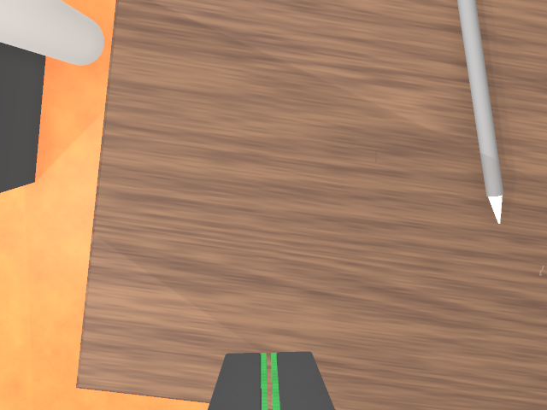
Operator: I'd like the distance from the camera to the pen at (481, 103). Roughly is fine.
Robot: It's about 31 centimeters away.
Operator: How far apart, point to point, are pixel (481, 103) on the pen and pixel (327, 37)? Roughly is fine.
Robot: 9 centimeters
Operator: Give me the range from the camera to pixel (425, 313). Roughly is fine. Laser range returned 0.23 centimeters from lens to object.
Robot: It looks closer to 34 centimeters, so I'd double-check that 0.23 centimeters.
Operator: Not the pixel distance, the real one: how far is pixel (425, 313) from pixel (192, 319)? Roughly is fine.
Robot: They're about 14 centimeters apart.
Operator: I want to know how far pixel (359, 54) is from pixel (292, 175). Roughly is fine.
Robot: Somewhere around 8 centimeters.
